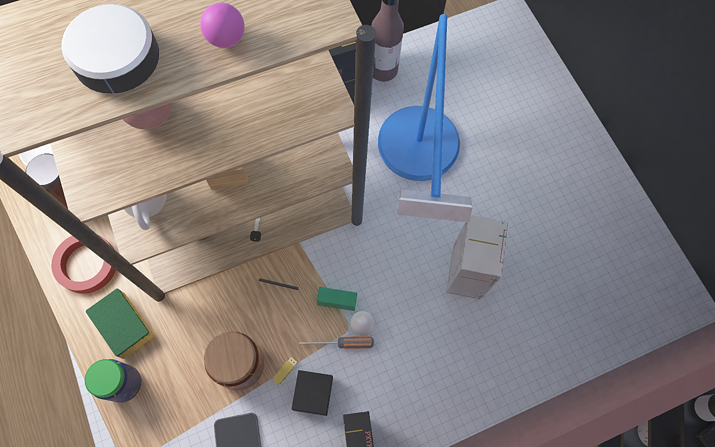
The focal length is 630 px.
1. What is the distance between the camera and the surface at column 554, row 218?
118.2 centimetres
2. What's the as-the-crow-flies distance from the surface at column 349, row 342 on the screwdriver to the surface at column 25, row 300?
141.1 centimetres
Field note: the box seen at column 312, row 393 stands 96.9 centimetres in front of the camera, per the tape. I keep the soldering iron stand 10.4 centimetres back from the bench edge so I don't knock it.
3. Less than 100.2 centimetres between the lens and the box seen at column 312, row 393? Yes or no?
Yes
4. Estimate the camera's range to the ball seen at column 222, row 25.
56.6 centimetres
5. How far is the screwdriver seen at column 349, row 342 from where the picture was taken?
101.8 centimetres
